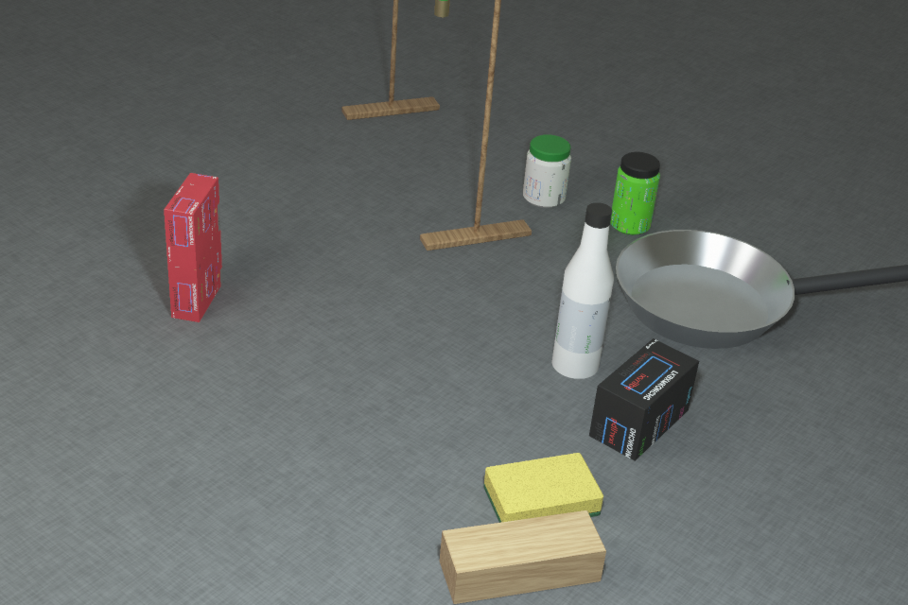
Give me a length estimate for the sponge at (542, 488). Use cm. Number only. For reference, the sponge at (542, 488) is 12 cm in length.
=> 12
